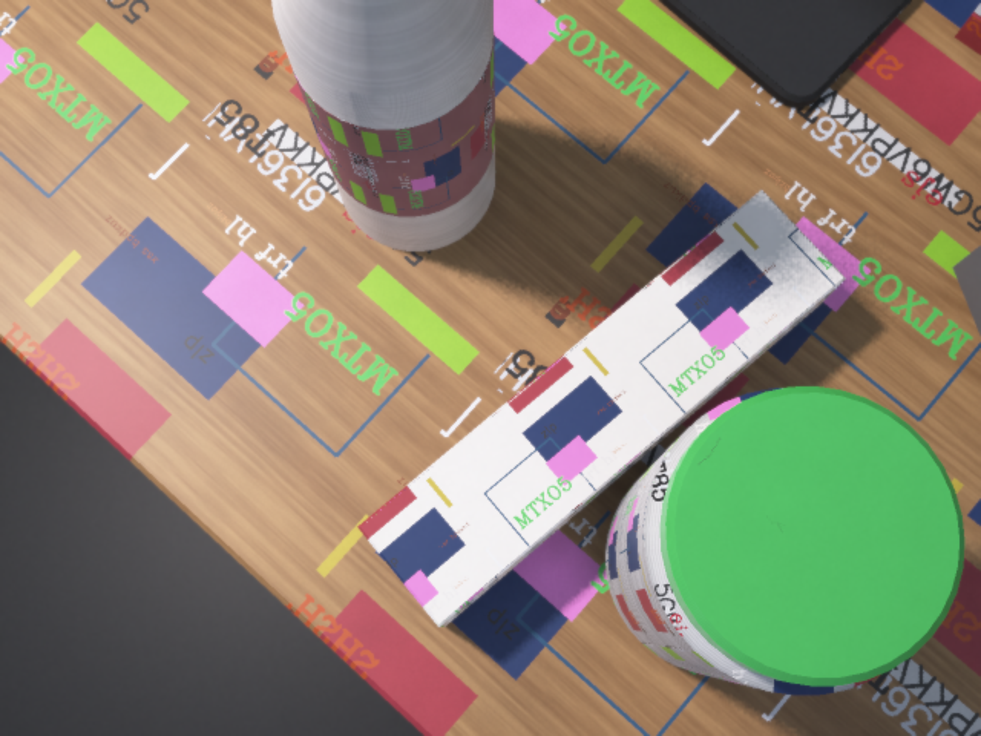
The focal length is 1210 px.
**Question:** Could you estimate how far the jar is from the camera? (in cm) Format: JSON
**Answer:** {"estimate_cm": 28.9}

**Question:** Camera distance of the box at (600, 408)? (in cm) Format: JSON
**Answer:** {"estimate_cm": 40.3}

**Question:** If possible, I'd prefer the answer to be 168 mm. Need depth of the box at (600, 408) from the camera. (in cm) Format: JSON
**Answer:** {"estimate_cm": 40.3}

